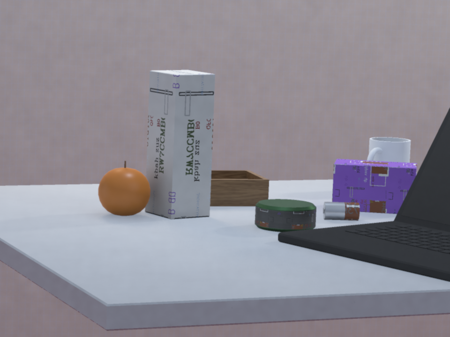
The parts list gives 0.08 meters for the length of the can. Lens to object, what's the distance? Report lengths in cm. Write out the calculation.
Physical size ≈ 8.0 cm (as stated)
Opposite edges: (255, 215), (315, 215)
Size in pixels = 315 − 255 = 60 px
Focal length ≈ 1840 px
Depth = focal length × physical size ÷ size in pixels = 1840 × 8.0 ÷ 60 = 245.3 cm
